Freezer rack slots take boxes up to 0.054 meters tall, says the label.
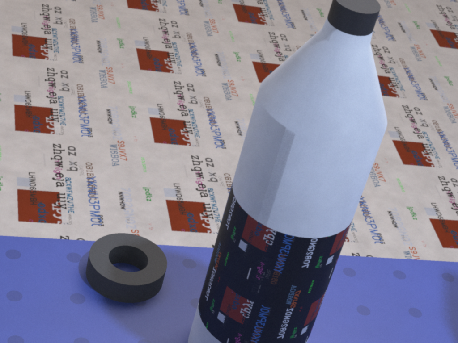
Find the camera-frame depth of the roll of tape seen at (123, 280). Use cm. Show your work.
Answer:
True size ≈ 6.2 cm
Edge pixels: (88, 258), (164, 277)
Size in the image = √((164 − 88)² + (277 − 258)²) = 78 px
Focal length ≈ 1120 px
Distance from the camera = focal length × true size ÷ size in the image = 1120 × 6.2 ÷ 78 = 89.0 cm
